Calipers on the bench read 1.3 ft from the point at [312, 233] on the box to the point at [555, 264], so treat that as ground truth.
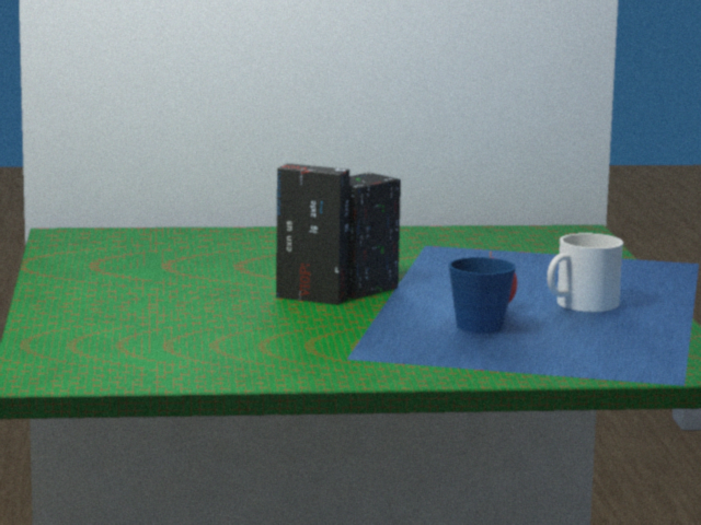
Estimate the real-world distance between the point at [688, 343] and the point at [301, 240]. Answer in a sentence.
A string stretched from the point at [688, 343] to the point at [301, 240] would measure 2.1 ft.

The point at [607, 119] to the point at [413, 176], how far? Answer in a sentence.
The Euclidean distance from the point at [607, 119] to the point at [413, 176] measures 1.3 ft.

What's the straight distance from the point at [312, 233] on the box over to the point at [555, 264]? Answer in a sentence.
A string stretched from the point at [312, 233] on the box to the point at [555, 264] would measure 1.3 ft.

